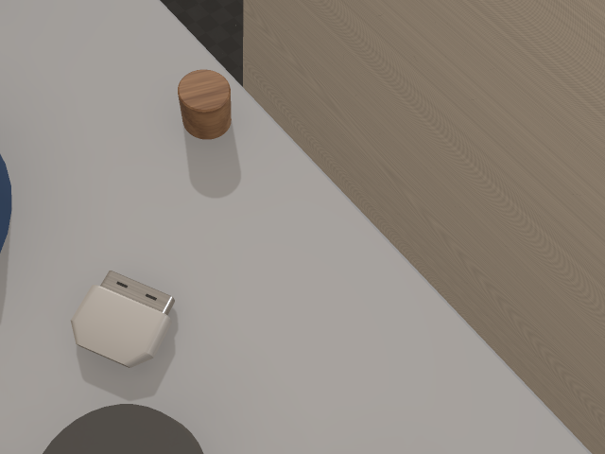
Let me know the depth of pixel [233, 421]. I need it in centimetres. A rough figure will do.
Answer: 17 cm
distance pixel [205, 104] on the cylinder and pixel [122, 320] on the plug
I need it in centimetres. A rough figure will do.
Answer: 9 cm
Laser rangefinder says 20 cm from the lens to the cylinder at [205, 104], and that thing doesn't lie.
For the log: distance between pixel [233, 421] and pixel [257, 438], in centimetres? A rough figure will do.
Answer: 1 cm
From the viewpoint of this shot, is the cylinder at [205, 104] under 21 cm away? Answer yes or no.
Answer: Yes
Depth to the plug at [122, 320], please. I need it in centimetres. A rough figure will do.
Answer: 17 cm
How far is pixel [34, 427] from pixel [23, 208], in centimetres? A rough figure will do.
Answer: 8 cm
